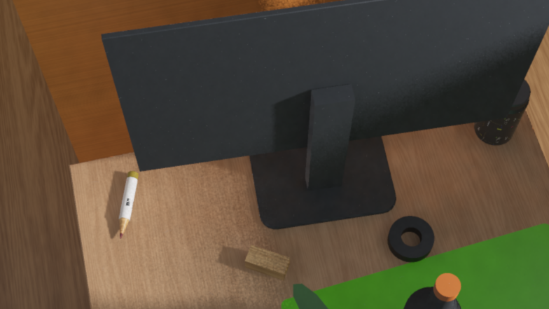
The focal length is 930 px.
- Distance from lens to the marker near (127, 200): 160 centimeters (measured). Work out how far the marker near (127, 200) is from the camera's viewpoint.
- 160 centimeters
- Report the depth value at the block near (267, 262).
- 153.5 centimeters
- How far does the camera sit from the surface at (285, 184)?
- 162.4 centimeters
